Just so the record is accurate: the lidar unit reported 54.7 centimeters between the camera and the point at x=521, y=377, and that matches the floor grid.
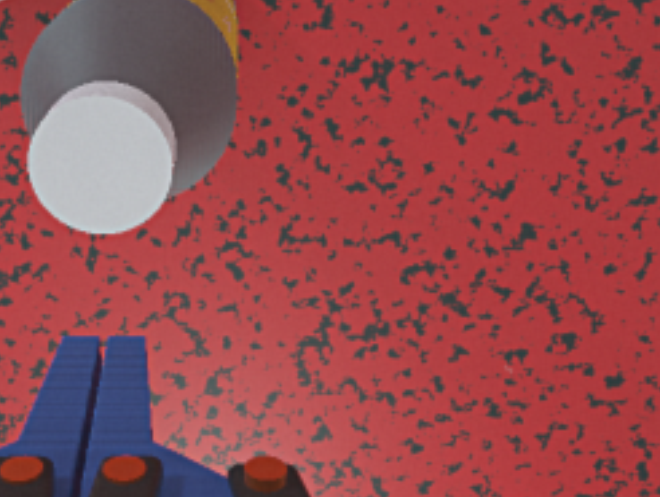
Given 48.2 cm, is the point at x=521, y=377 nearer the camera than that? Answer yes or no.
No
